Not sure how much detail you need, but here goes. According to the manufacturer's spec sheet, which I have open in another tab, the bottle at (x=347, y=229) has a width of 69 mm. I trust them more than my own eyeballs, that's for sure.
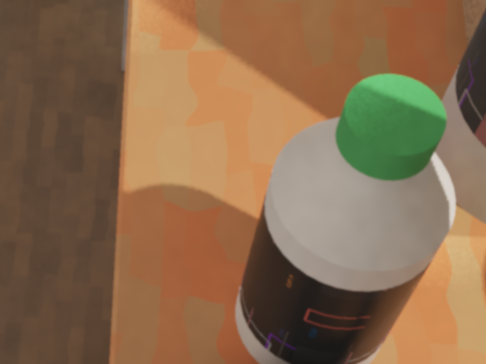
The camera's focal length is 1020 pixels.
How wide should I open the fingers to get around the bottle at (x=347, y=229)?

69 mm.

